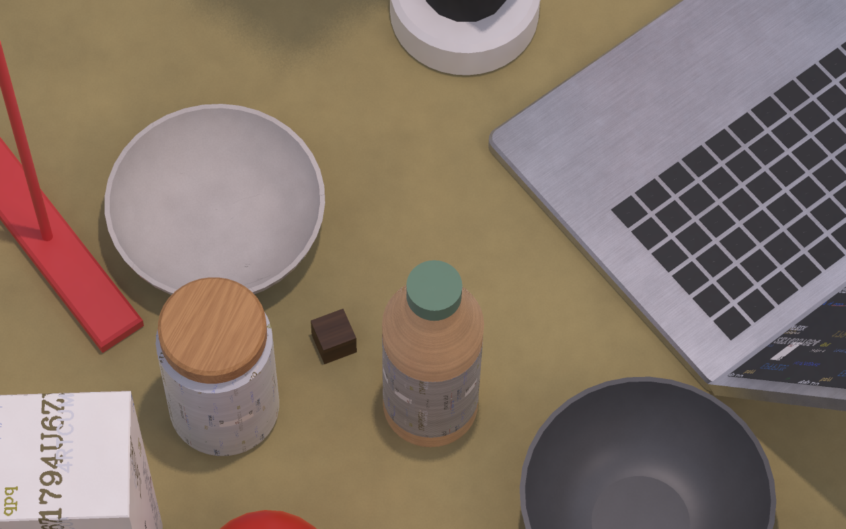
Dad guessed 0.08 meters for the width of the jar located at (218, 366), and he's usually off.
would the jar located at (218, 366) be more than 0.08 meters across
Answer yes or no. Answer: No.
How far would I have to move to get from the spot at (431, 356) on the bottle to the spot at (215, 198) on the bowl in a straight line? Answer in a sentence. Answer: From the spot at (431, 356) on the bottle to the spot at (215, 198) on the bowl it is 0.24 meters.
